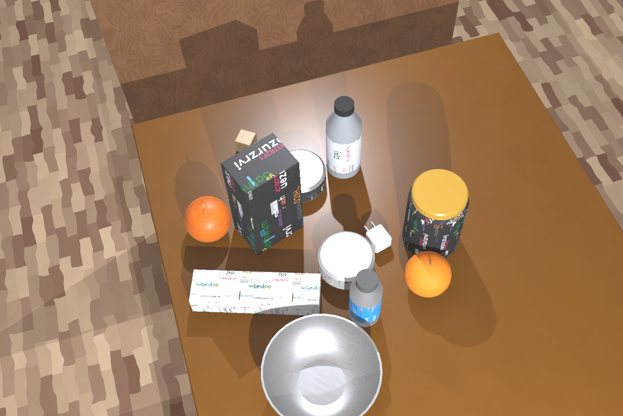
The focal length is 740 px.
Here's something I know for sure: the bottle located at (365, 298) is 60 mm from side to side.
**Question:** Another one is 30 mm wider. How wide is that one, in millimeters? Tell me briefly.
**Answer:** That would be 90 mm.

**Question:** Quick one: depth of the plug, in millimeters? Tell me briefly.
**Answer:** 1529 mm.

